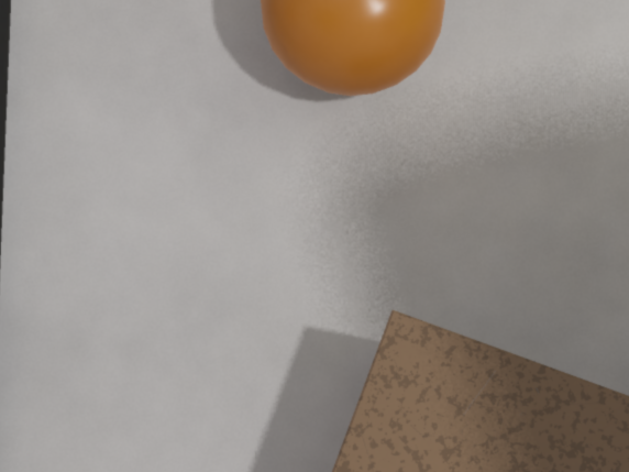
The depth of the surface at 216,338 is 32.9in.
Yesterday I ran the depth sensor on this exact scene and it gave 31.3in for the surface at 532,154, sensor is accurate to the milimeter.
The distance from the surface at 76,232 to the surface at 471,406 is 6.1in.
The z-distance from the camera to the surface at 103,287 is 31in.
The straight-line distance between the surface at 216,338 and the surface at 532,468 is 5in.
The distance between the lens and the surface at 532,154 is 31.3in.
